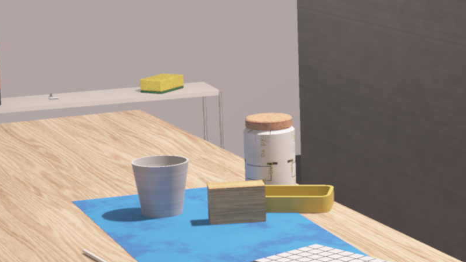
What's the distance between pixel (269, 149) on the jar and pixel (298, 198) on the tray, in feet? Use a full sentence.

Pixel (269, 149) on the jar and pixel (298, 198) on the tray are 0.4 feet apart.

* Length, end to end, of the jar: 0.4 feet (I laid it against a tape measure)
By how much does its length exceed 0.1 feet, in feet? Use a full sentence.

It works out to 0.3 feet.

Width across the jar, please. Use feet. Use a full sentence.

The physical width of the jar comes out to 0.3 feet.

